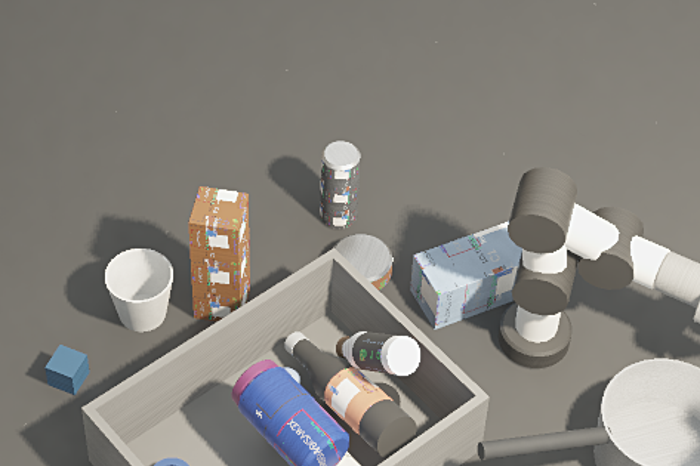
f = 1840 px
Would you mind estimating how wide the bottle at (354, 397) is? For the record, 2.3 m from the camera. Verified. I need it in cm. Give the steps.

Depth = 230.0 cm (your figure)
Edges: (332, 407), (363, 374)
Apparent span = √((363 - 332)² + (407 - 374)²) = 45 px
Real span = depth × apparent span / focal length = 230.0 × 45 / 1840 = 5.6 cm
